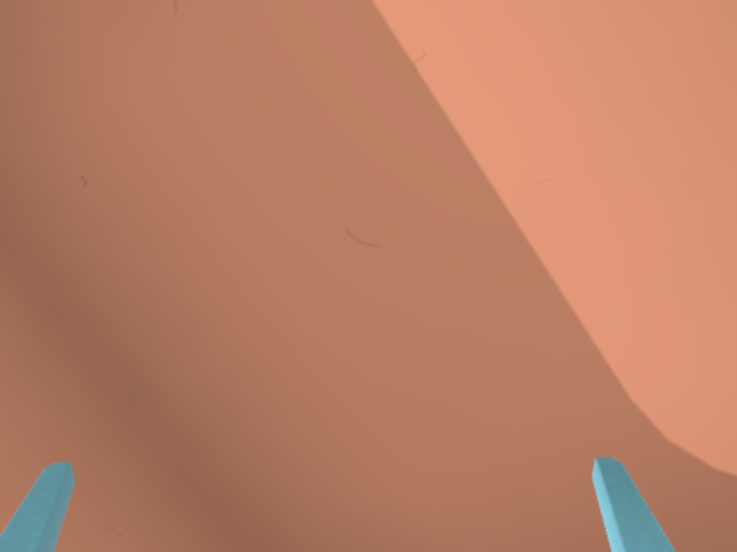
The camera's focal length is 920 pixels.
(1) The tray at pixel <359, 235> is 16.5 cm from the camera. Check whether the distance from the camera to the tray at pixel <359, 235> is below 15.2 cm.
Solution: No
